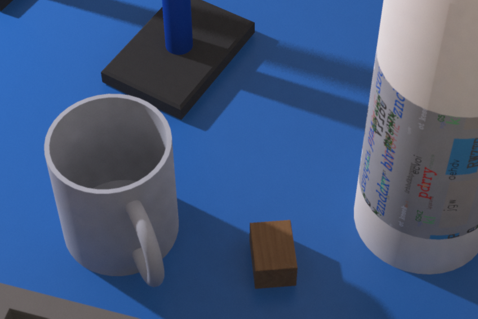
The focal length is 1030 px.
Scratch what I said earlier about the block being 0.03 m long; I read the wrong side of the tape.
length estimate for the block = 0.041 m
